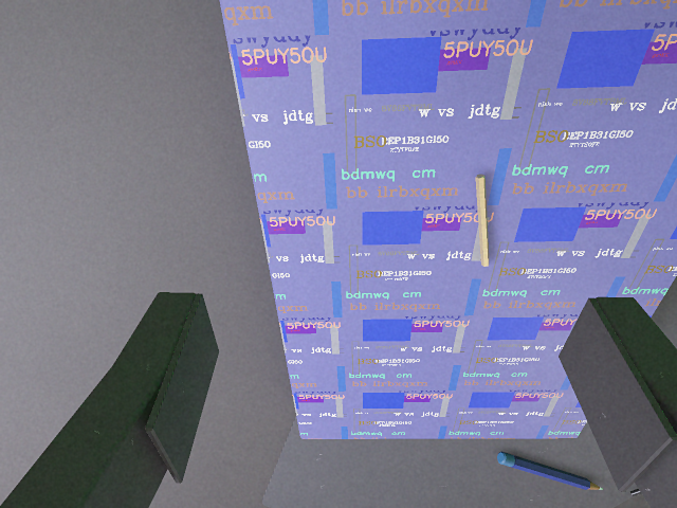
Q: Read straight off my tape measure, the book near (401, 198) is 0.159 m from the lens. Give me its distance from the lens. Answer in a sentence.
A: The distance from the camera to the book near (401, 198) is 0.159 m.
